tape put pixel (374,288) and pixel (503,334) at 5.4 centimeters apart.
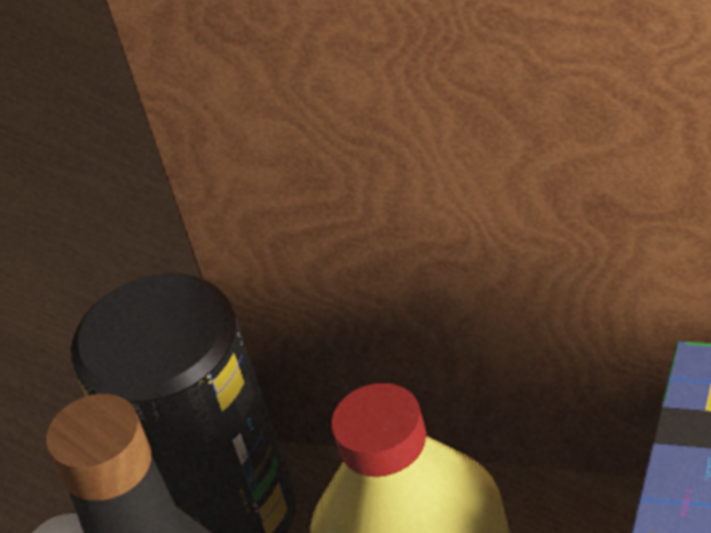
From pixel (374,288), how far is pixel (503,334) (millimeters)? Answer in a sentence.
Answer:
That's given as 54 mm.
